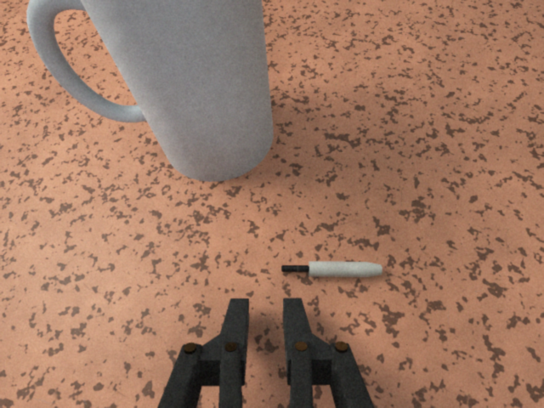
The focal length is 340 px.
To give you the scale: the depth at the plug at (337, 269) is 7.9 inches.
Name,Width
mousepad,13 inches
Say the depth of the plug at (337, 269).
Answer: 7.9 inches
